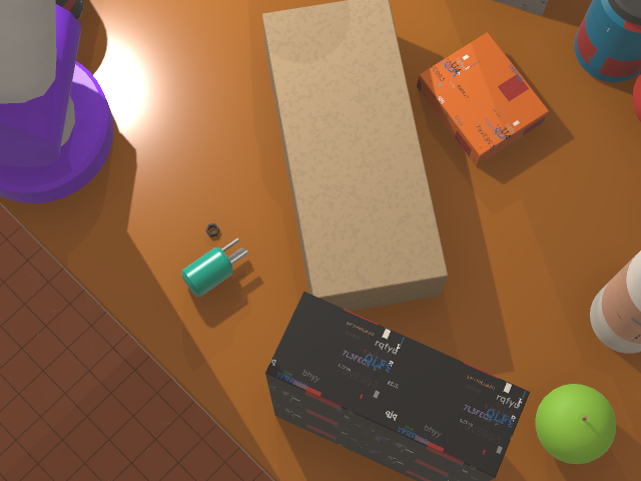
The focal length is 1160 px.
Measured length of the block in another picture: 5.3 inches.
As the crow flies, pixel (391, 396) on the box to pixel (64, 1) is 18.3 inches.
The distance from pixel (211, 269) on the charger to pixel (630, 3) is 15.2 inches.
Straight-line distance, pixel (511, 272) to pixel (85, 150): 14.3 inches.
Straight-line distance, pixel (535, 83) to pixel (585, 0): 3.7 inches.
